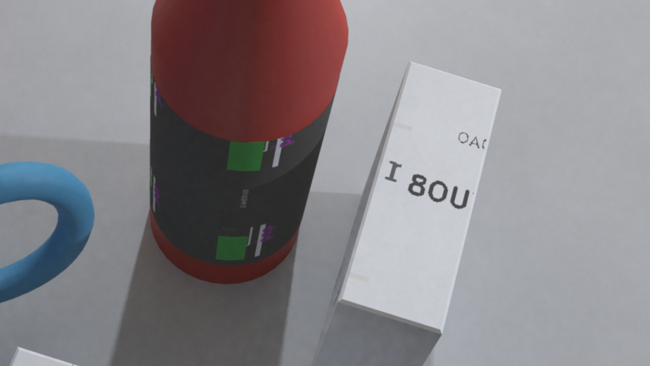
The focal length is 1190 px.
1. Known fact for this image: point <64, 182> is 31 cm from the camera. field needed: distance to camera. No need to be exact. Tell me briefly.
Point <64, 182> is at a depth of 31 cm.
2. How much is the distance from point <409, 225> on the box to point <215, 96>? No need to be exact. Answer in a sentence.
From point <409, 225> on the box to point <215, 96> it is 6 cm.
